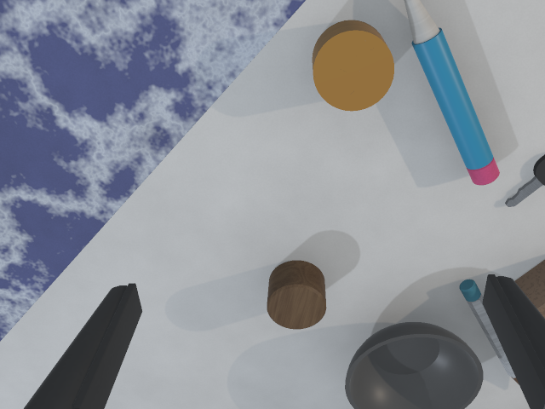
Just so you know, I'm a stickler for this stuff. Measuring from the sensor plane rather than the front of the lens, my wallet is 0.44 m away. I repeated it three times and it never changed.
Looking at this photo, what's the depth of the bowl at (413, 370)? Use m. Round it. 0.37
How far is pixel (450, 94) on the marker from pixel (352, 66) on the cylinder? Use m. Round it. 0.05
